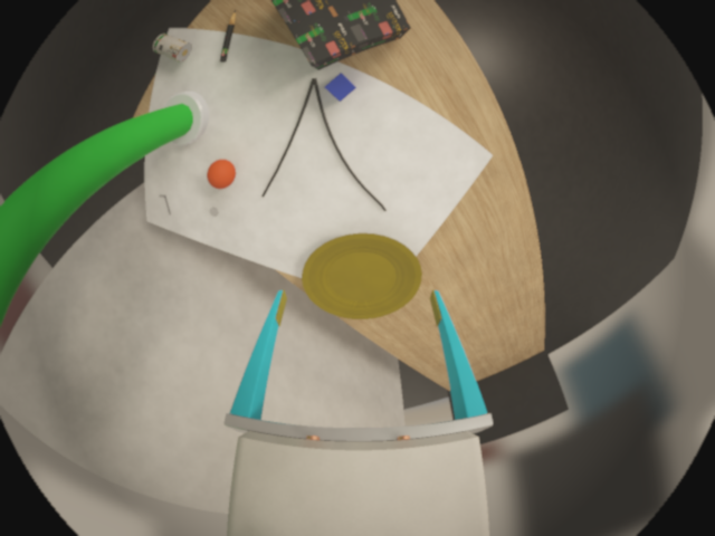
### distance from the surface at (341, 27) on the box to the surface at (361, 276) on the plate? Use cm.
42.9cm

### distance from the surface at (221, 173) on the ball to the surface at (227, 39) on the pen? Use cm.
20.7cm

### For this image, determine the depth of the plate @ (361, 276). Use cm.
49.3cm

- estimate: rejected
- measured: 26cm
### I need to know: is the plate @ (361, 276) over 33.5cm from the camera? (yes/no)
No

